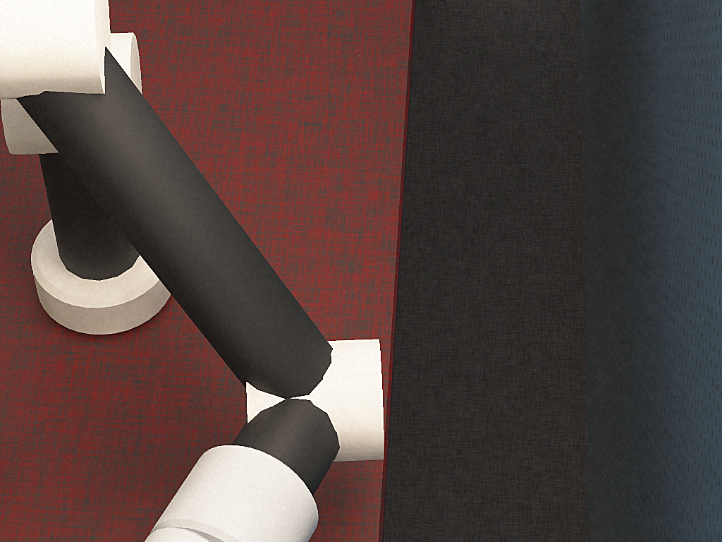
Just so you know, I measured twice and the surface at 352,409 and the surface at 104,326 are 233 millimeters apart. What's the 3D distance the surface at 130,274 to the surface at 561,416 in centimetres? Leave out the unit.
96.8
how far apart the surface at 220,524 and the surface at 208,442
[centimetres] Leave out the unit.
20.7
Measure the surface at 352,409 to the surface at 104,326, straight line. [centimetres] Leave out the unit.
23.3
